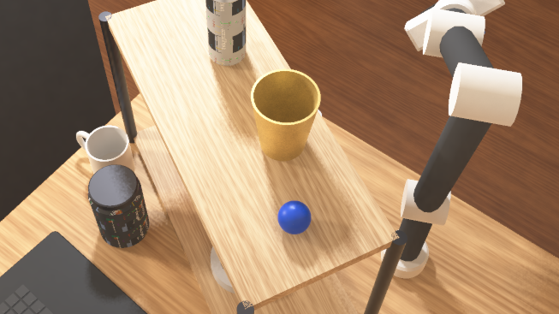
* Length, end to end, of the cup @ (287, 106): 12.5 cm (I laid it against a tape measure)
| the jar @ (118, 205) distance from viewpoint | 120.8 cm |
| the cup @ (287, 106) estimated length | 12.5 cm |
